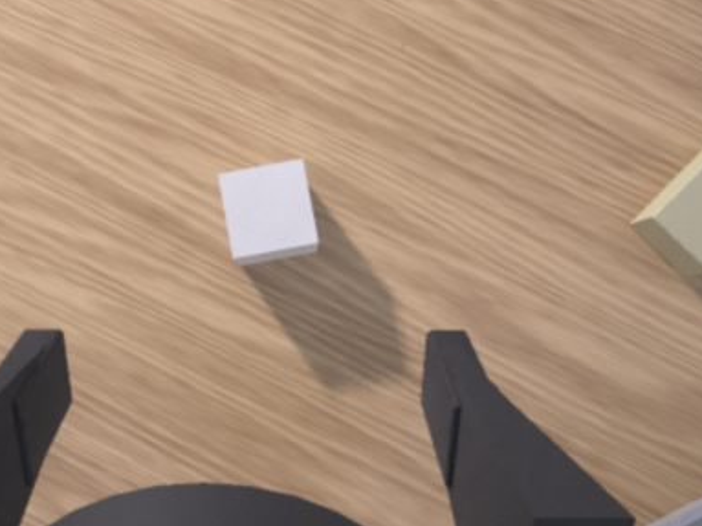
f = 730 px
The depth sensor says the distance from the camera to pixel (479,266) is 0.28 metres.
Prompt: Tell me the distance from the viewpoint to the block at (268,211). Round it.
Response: 0.25 metres.

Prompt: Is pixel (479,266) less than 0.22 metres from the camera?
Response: nope

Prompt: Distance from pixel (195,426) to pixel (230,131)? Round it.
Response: It comes to 0.11 metres.

